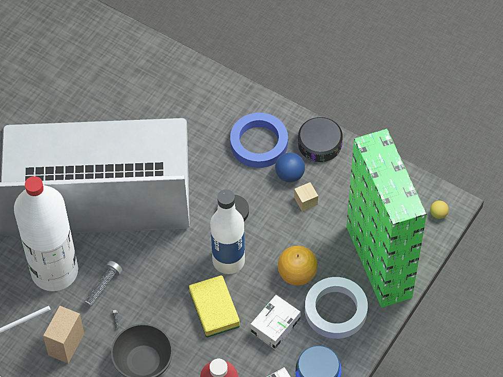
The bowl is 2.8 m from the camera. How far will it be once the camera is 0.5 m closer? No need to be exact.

2.3 m.

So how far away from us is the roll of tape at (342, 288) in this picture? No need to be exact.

Approximately 2.8 m.

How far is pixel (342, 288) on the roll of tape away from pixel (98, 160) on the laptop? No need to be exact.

Approximately 0.5 m.

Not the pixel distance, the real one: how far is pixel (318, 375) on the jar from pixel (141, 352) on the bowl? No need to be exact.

Approximately 0.3 m.

